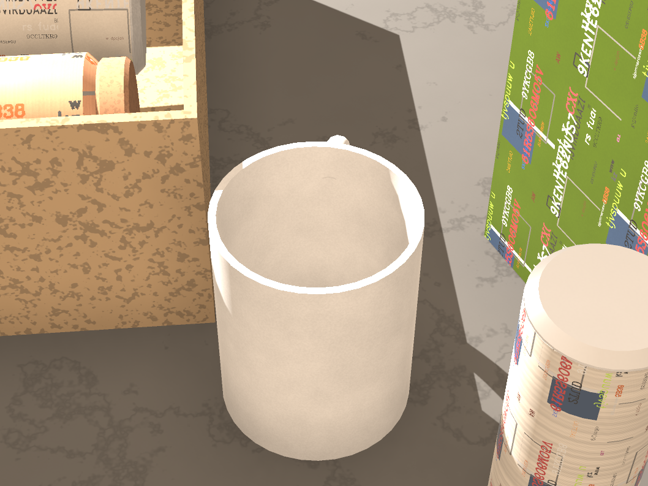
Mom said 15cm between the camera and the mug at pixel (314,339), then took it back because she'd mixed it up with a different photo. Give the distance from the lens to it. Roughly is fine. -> 45cm
